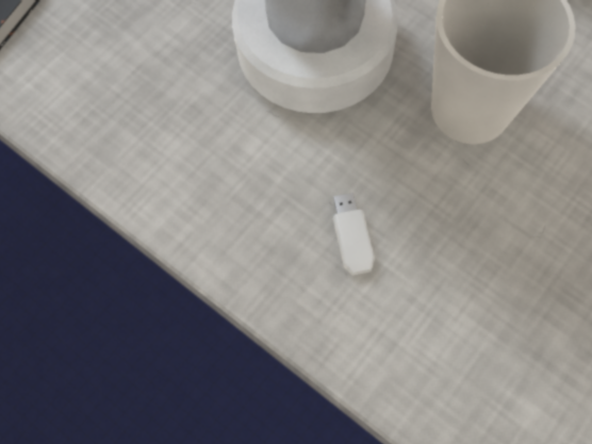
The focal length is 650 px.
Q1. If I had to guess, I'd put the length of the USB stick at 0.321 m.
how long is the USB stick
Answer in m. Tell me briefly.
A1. Around 0.049 m, longest side.

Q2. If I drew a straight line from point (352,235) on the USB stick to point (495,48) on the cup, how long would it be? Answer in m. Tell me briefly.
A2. approx 0.144 m

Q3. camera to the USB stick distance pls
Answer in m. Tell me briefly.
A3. Roughly 0.371 m.

